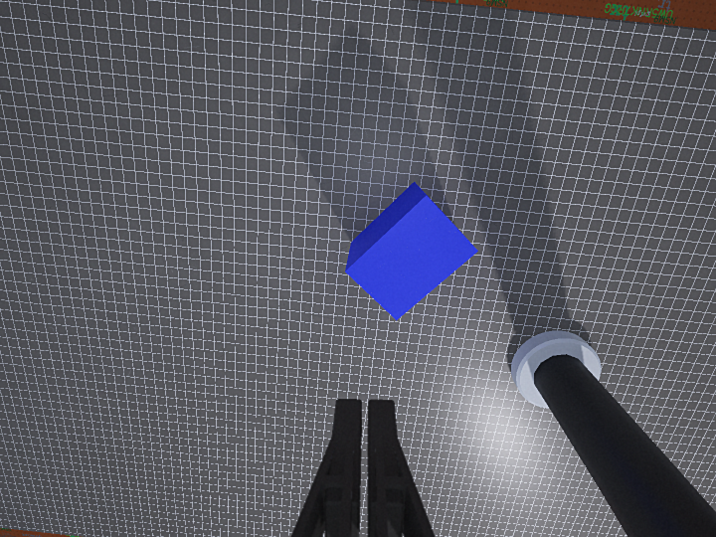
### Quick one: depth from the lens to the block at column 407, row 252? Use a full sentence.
The camera is separated from the block at column 407, row 252 by 0.304 m.

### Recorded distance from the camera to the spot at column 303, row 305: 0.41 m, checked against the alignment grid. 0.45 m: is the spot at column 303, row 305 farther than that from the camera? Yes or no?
no

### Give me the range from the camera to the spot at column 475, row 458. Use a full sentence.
Seen from the camera, the spot at column 475, row 458 lies at a depth of 0.47 m.

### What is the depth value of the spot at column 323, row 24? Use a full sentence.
The spot at column 323, row 24 sits 0.323 m from the camera.

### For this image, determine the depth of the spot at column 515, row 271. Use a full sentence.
Relative to the camera, the spot at column 515, row 271 sits at a depth of 0.389 m.

